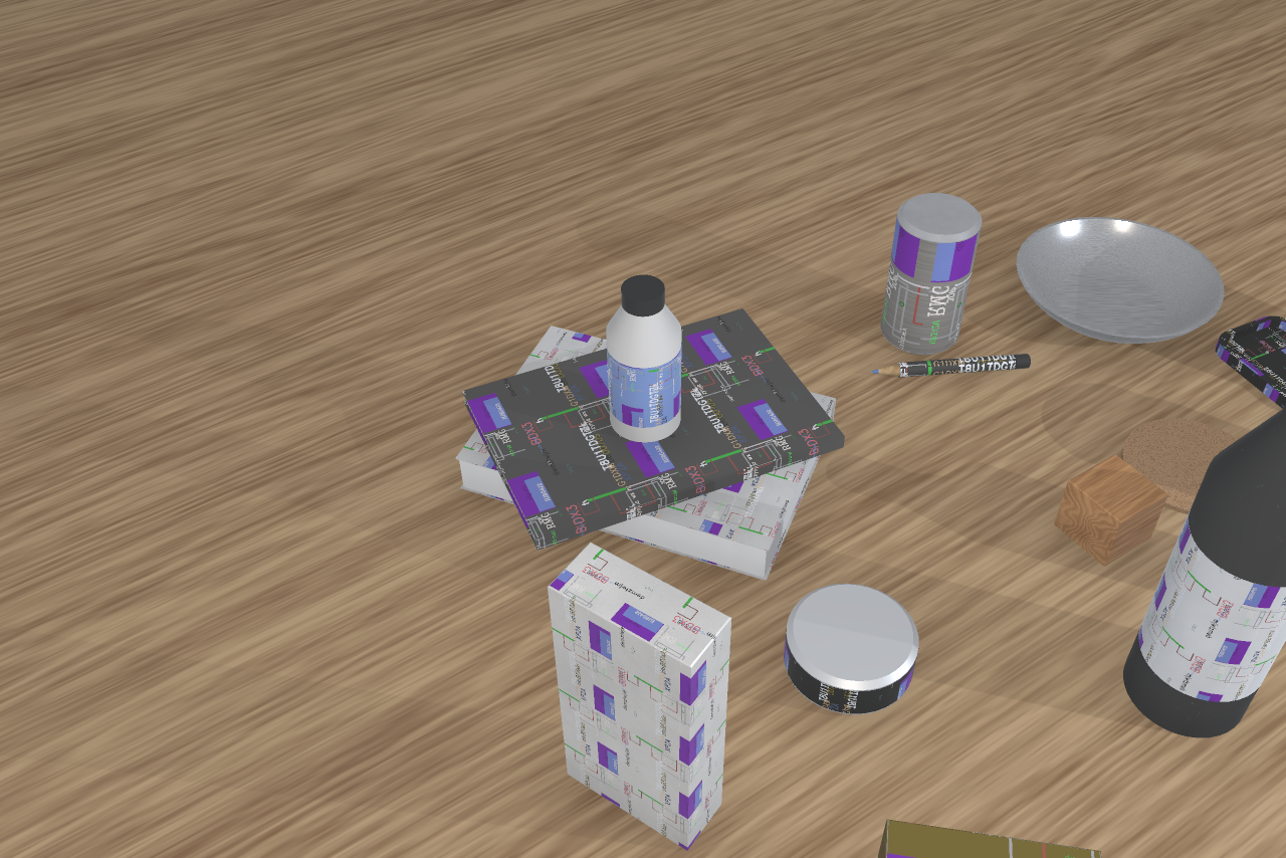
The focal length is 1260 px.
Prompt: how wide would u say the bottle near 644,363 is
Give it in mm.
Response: ~51mm

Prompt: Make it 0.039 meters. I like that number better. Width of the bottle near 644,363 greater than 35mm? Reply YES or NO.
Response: YES

